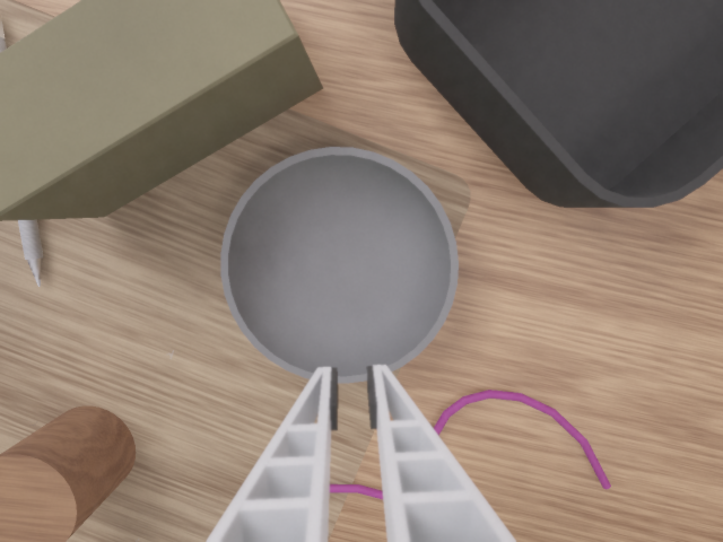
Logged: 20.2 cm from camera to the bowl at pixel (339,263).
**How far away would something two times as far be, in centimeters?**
40.4 cm.

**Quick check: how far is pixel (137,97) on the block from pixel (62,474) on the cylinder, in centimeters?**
14.6 cm.

